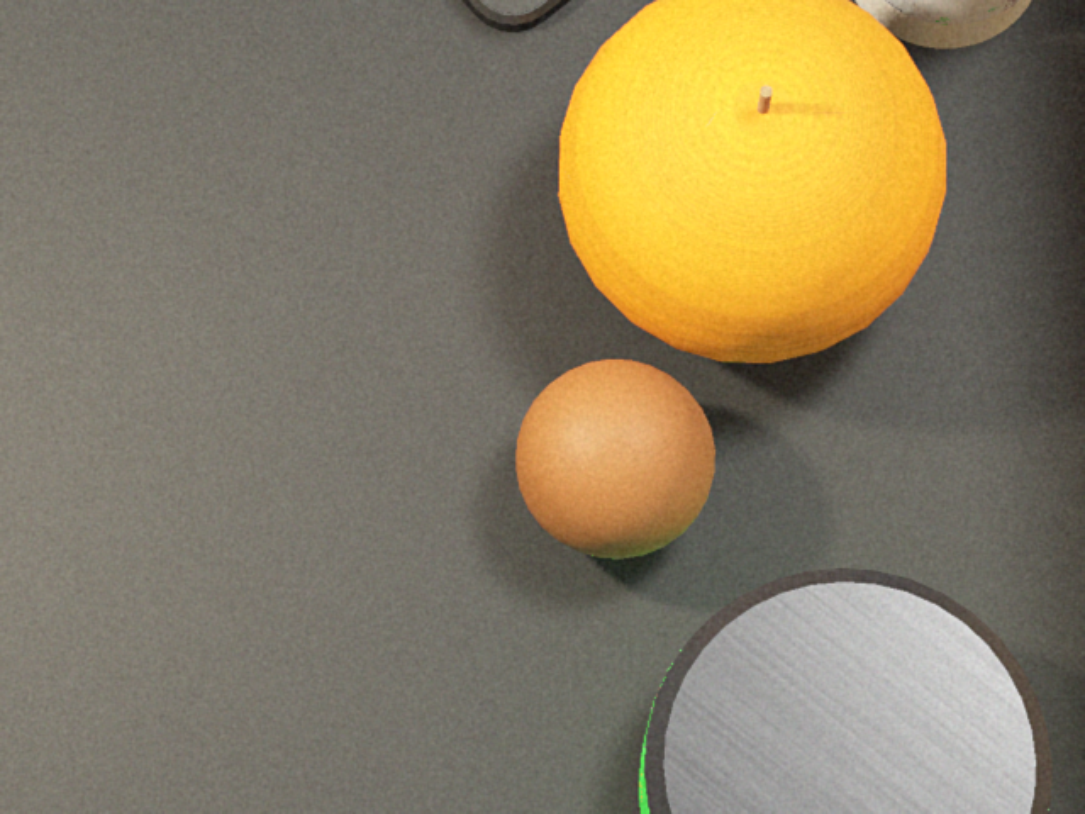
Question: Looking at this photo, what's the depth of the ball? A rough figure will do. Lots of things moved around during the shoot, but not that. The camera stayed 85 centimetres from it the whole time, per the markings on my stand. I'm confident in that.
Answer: 85 centimetres

